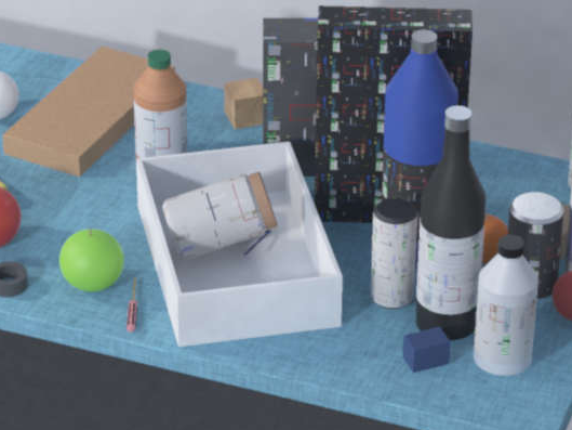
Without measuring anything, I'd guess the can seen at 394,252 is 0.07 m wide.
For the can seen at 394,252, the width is 0.05 m.
